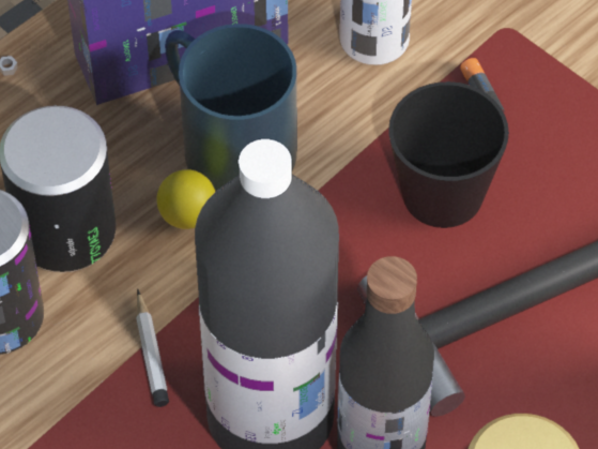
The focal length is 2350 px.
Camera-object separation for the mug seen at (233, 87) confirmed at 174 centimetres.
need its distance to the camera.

174 centimetres

